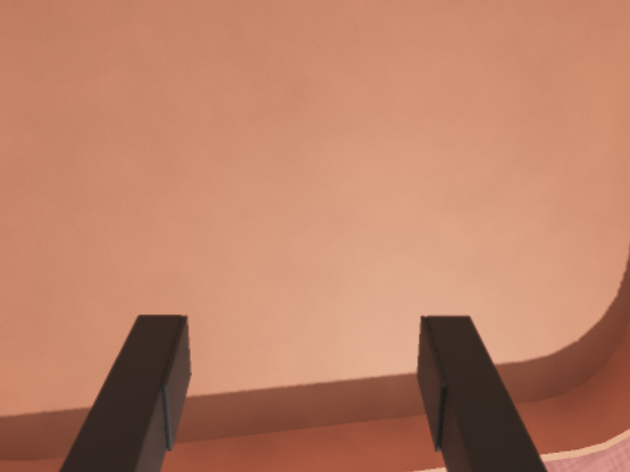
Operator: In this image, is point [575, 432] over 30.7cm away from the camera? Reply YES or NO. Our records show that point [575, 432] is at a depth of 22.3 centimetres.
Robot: NO
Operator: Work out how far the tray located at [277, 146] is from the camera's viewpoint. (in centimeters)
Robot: 18.6
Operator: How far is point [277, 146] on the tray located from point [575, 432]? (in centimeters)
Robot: 12.5
